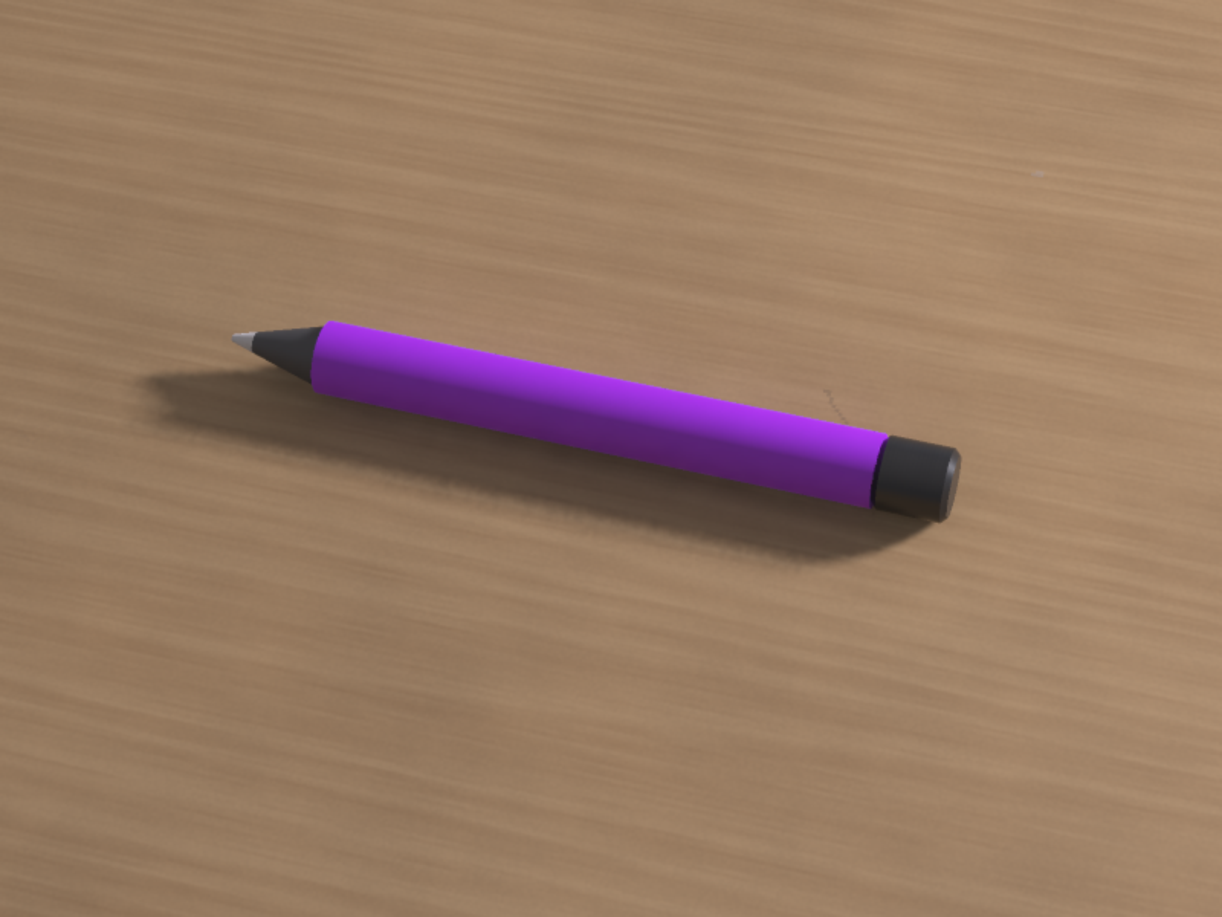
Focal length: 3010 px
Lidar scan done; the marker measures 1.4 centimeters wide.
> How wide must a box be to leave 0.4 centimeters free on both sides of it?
2.2 centimeters
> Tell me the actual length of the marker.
14.6 centimeters
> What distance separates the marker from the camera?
57.1 centimeters
